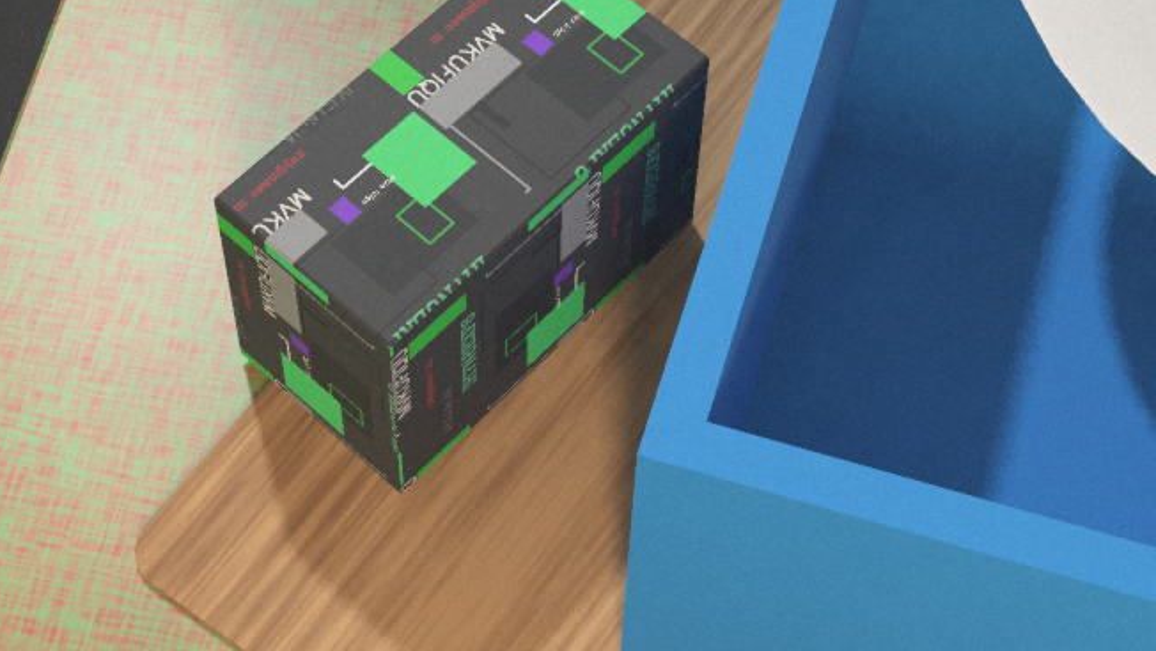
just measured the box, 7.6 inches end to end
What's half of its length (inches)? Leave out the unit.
3.8
